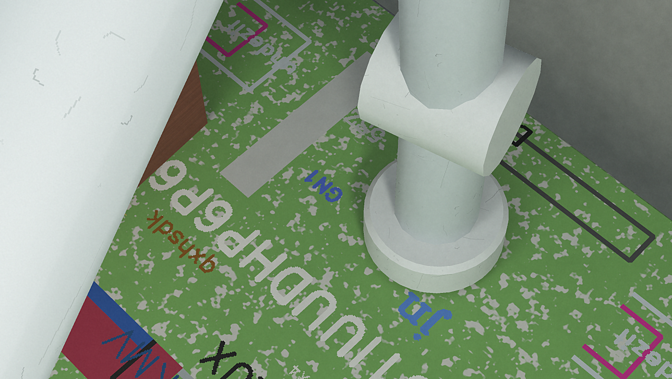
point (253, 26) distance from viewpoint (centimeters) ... 96
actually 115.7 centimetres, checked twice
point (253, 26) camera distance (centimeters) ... 115.7
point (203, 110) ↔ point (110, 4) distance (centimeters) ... 76.5
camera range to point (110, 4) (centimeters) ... 31.8
